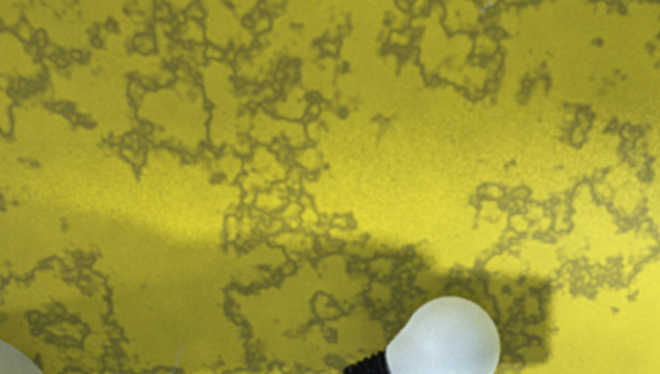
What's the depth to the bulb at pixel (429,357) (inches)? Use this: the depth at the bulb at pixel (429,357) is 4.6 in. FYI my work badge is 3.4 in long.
4.6

